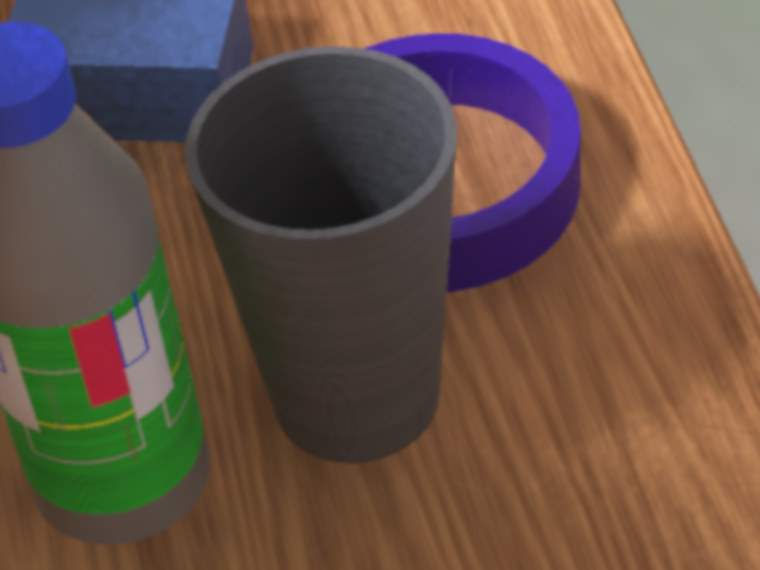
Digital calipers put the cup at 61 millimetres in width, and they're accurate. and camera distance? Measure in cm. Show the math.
True size = 6.1 cm, as given
Endpoints: (232, 291), (450, 213)
Size in pixels = sqrt((450 - 232)**2 + (291 - 213)**2) = 232 px
Focal length ~ 2110 px
Distance = focal length * true size / size in pixels = 2110 * 6.1 / 232 = 55.5 cm
